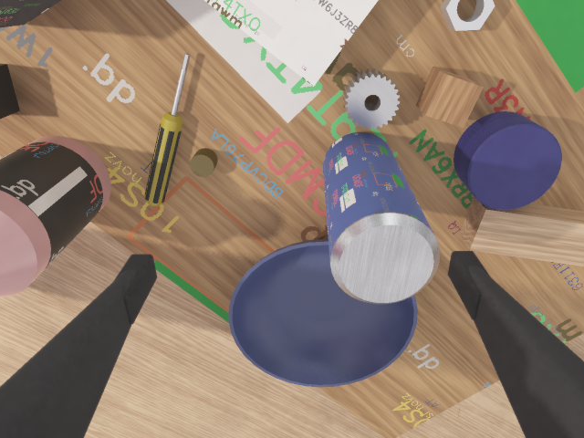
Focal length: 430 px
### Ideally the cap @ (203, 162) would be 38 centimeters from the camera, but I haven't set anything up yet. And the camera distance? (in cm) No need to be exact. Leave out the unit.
31

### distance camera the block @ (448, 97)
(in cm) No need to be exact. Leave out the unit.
27

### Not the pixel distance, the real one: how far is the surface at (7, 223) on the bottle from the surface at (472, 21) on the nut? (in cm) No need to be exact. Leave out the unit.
29

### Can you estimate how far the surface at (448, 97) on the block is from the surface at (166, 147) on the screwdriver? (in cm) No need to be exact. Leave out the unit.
19

